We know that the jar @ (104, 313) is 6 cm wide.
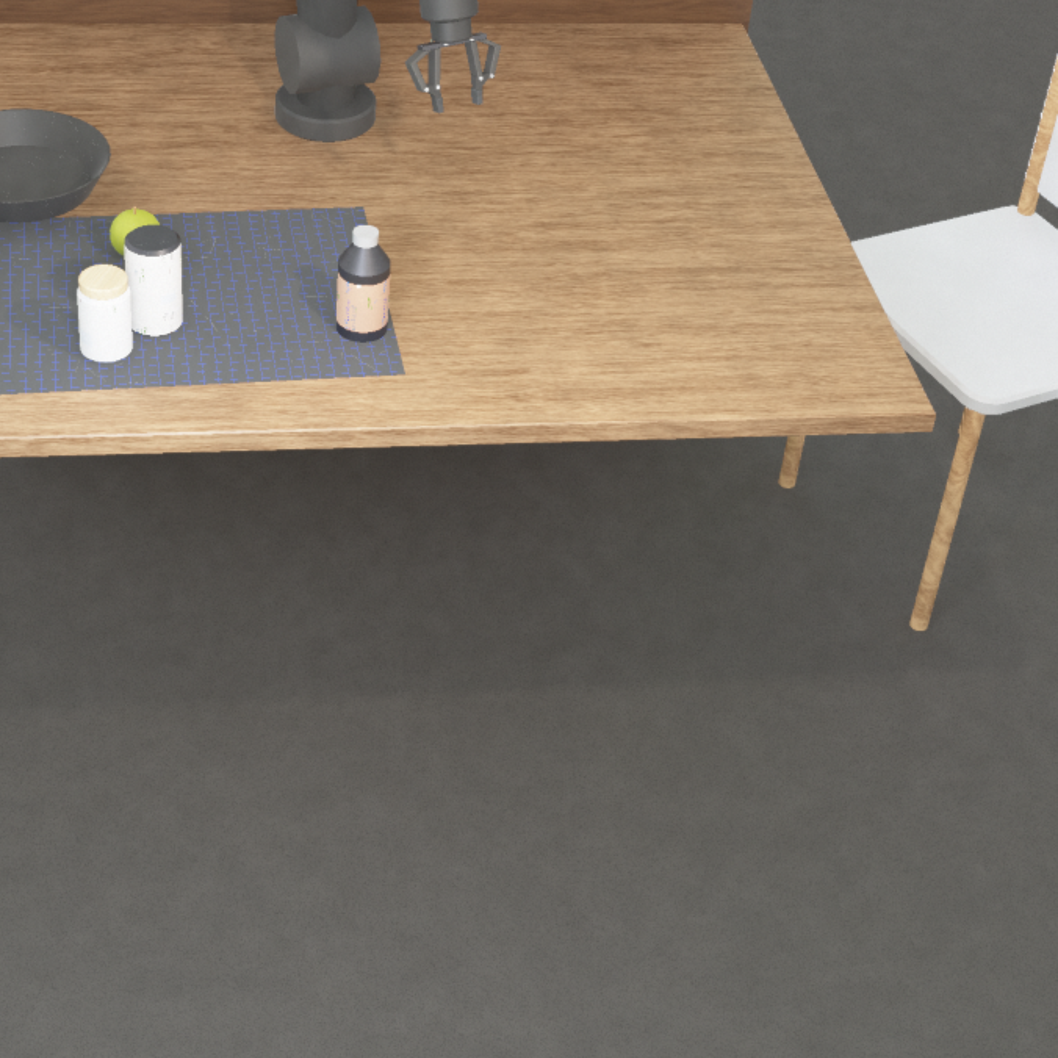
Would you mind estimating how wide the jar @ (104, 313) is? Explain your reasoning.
Real span = 6.0 cm (as stated)
There's nothing to calculate: the width is 6.0 cm.
